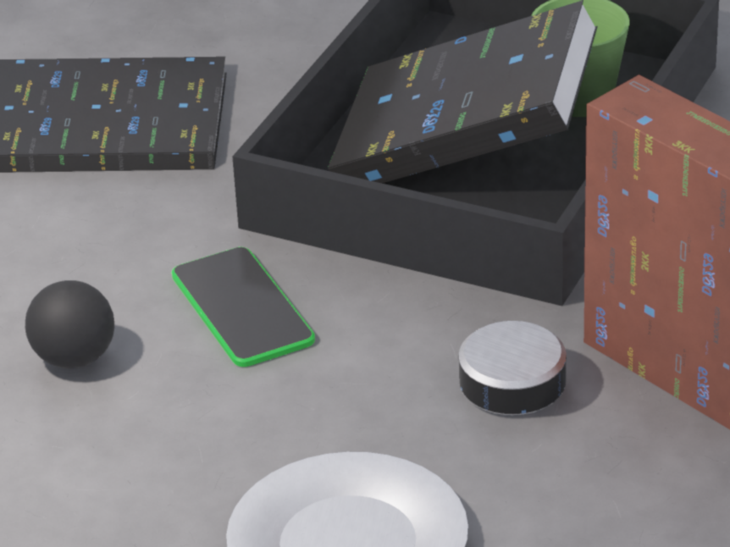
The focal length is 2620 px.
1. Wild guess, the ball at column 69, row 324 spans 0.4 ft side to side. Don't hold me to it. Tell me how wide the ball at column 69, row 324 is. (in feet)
Just about 0.2 ft.
